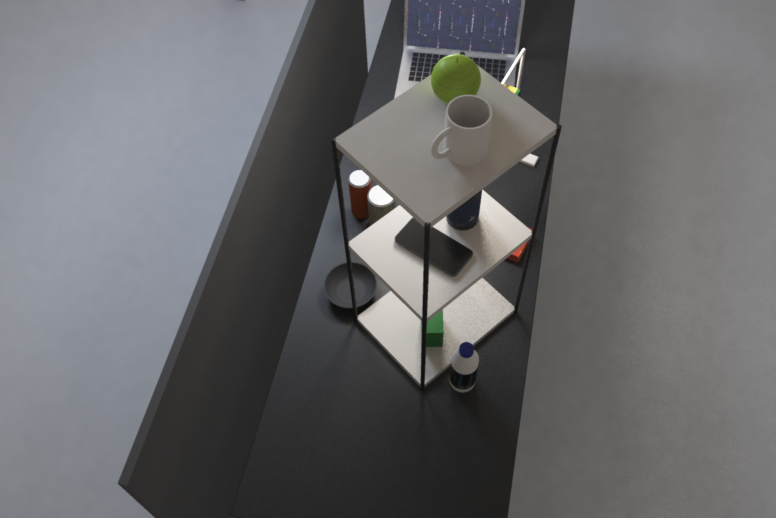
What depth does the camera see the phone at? 150.6 centimetres
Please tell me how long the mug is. 10.7 centimetres
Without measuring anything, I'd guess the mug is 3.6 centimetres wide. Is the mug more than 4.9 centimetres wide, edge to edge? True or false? true
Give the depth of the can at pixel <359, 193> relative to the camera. 185.8 centimetres
